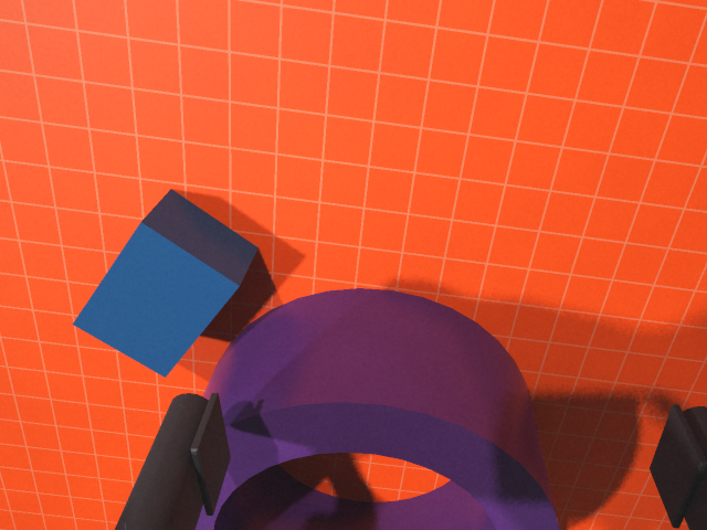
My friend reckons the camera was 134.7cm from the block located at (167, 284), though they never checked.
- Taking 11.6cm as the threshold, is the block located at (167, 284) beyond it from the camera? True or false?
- true
